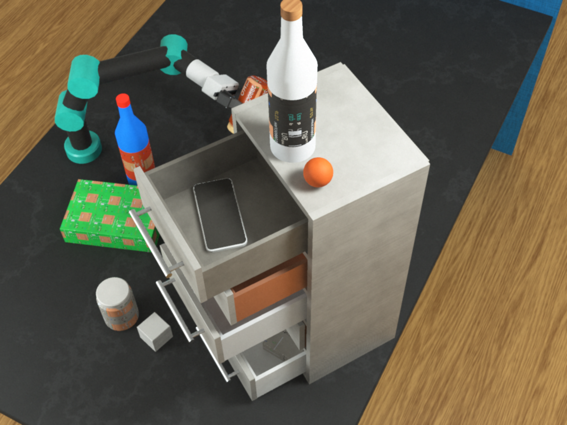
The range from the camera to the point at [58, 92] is 3.2m.
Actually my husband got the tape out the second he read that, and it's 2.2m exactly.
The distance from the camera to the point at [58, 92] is 2.2m.
